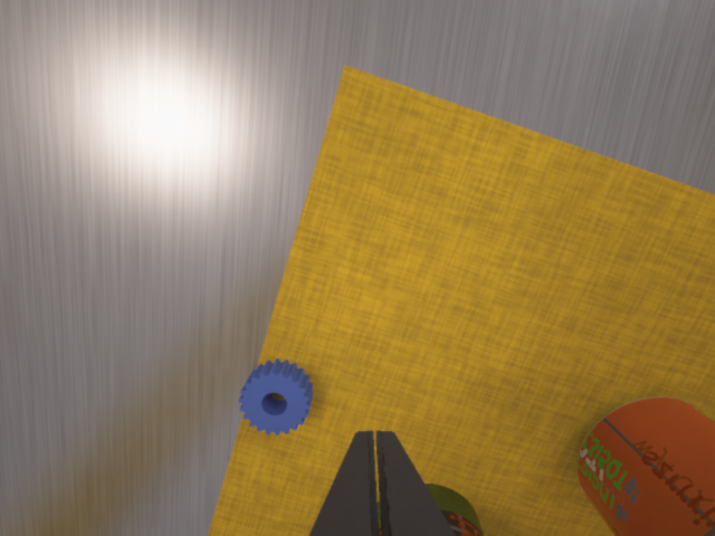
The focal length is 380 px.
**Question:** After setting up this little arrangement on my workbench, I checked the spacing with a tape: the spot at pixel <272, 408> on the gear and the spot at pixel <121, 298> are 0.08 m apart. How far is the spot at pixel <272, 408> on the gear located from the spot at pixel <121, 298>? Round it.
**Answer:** As the crow flies, the spot at pixel <272, 408> on the gear to the spot at pixel <121, 298> is 0.08 m.

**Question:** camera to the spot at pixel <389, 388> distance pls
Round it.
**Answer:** The depth of the spot at pixel <389, 388> is 0.17 m.

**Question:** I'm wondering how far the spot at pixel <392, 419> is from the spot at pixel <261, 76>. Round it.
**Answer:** The vector from the spot at pixel <261, 76> to the spot at pixel <392, 419> has a length of 0.15 m.

